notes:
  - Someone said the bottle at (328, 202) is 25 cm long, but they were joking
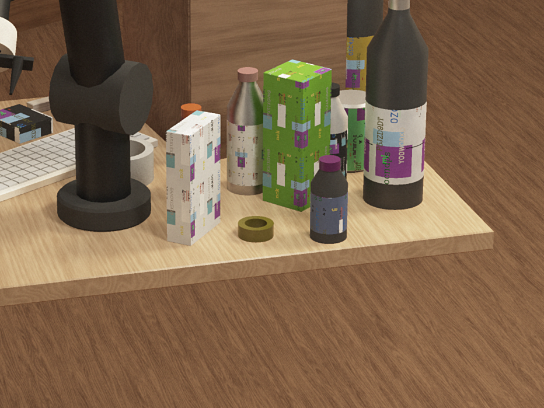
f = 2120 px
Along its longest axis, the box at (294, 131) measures 22 cm.
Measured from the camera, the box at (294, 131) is 305 cm away.
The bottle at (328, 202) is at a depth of 295 cm.
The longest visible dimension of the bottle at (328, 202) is 13 cm.
